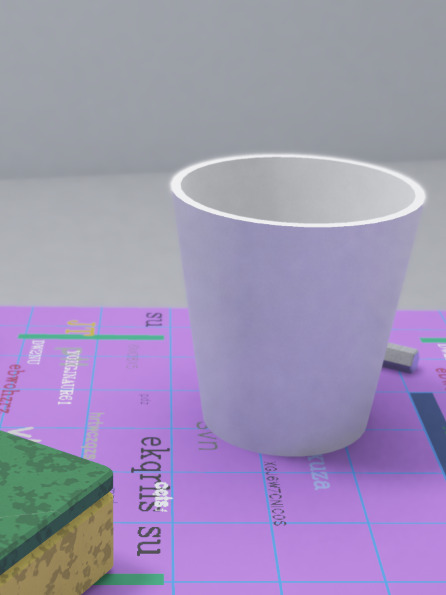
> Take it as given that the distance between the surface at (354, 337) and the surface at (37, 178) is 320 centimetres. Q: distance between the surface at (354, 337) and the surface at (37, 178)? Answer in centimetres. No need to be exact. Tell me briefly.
320 centimetres
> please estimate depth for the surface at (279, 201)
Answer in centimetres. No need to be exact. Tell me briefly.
The camera is 47 centimetres from the surface at (279, 201).
